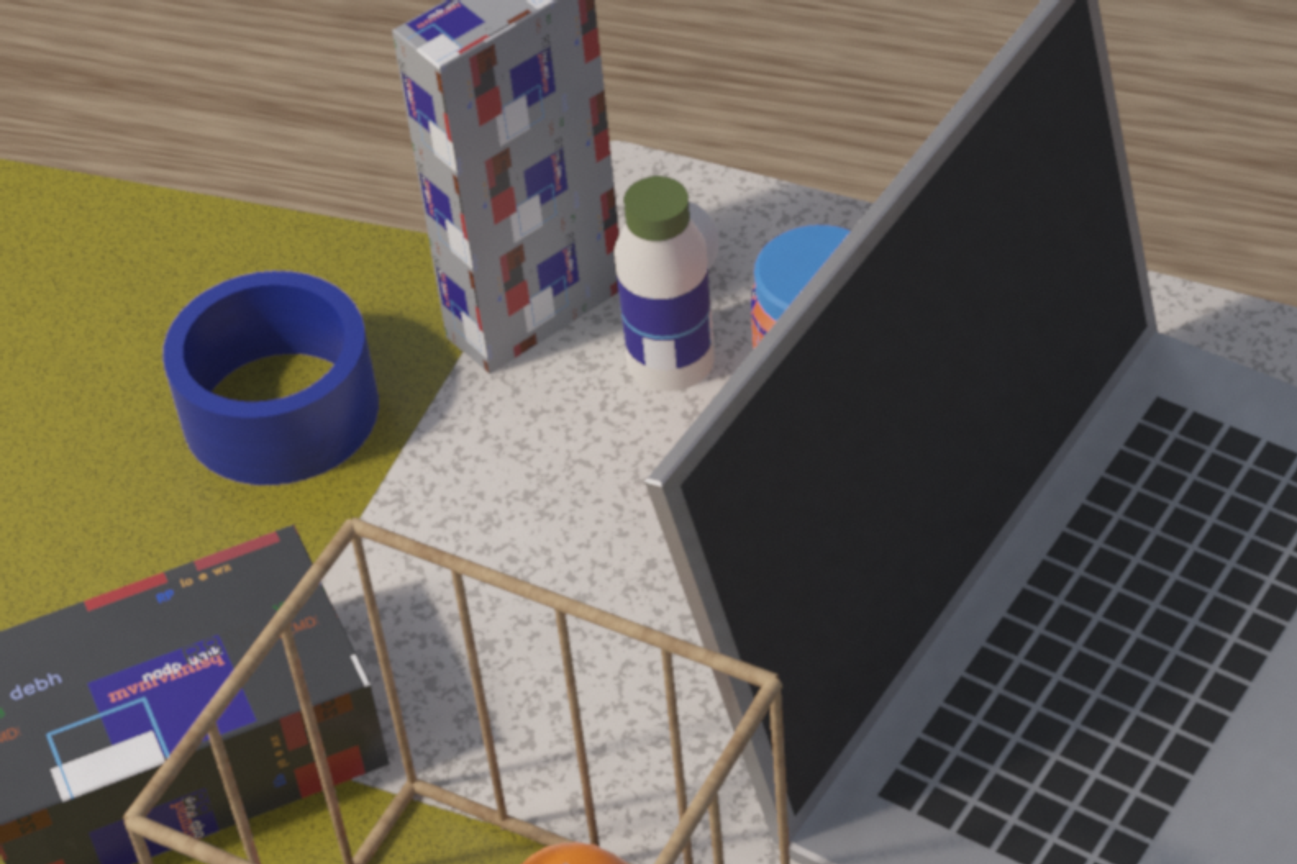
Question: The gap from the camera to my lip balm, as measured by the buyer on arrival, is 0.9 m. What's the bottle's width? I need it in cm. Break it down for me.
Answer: Distance from the camera ≈ 135.0 cm
Endpoints: (618, 288), (706, 279)
Apparent size = sqrt((706 - 618)^2 + (288 - 279)^2) = 88 px
Focal length ≈ 2900 px
Real size = distance from the camera * apparent size / focal length = 135.0 * 88 / 2900 = 4.1 cm
